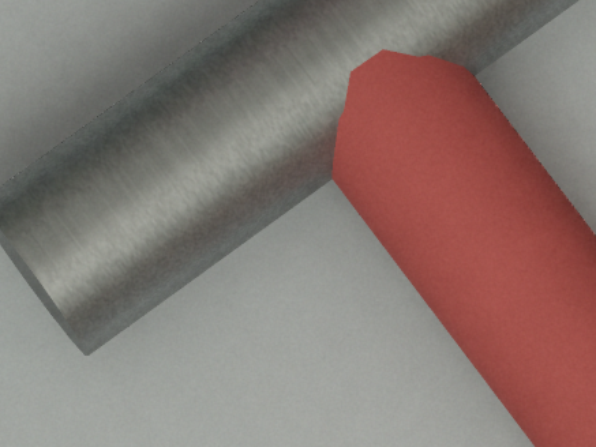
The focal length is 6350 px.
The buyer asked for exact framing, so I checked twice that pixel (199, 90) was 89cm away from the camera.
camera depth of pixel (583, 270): 88cm.
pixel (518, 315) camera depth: 88cm.
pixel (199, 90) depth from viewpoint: 89cm.
